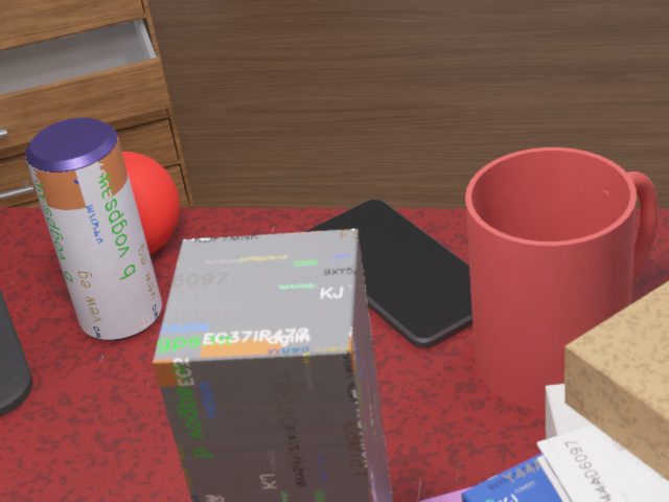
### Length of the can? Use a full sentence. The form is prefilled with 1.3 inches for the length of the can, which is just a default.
The longest visible dimension of the can is 5.5 inches.

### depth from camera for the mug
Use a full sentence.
In camera coordinates, the mug has a depth of 23.5 inches.

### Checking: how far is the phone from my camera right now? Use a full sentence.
The z-distance from the camera to the phone is 29.4 inches.

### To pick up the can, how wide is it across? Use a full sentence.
The span of the can from edge to edge is 2 inches.

